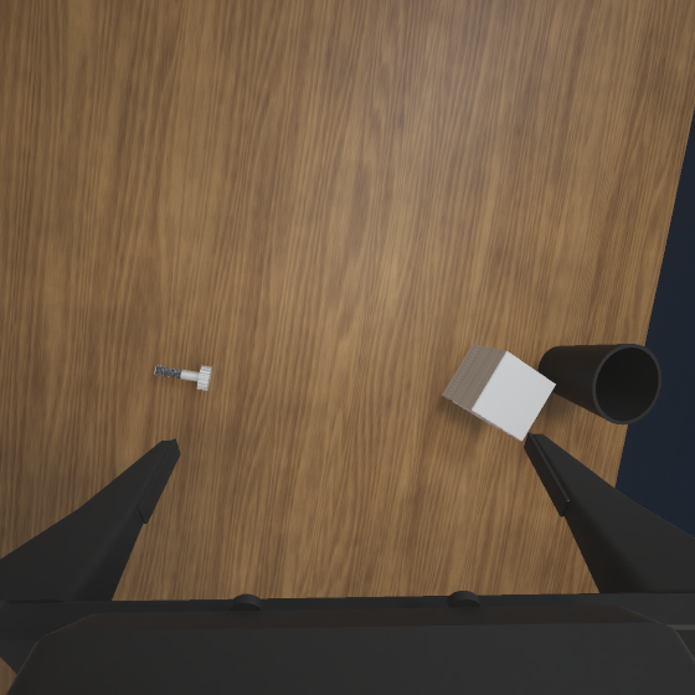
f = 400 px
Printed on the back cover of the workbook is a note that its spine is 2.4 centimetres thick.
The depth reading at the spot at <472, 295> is 37 centimetres.
